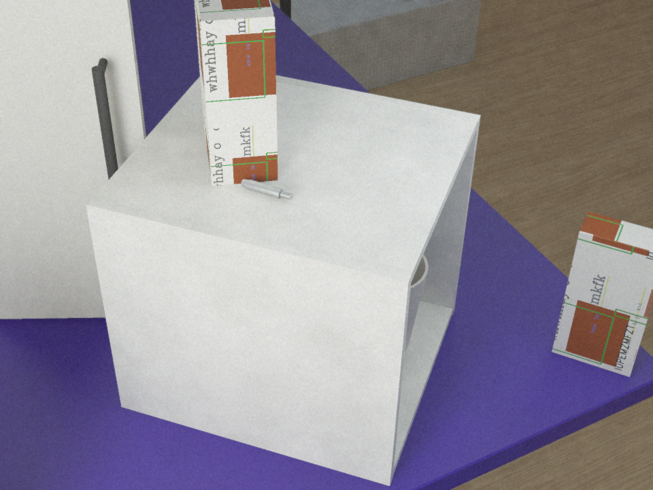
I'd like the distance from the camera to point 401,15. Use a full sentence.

The camera sees point 401,15 at a depth of 3210 millimeters.

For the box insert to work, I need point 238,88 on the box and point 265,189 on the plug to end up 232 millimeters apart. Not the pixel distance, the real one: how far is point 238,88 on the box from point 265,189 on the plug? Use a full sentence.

The segment joining point 238,88 on the box and point 265,189 on the plug has a length of 96 millimeters.

